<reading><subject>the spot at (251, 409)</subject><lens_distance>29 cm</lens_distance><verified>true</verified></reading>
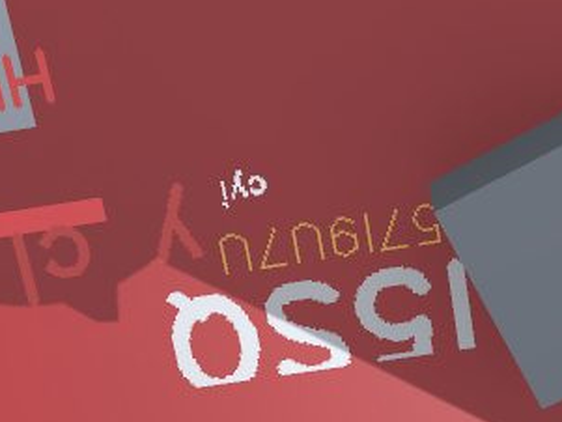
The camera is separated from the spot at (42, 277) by 28 cm.
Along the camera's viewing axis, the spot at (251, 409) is 29 cm out.
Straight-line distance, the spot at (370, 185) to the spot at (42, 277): 9 cm.
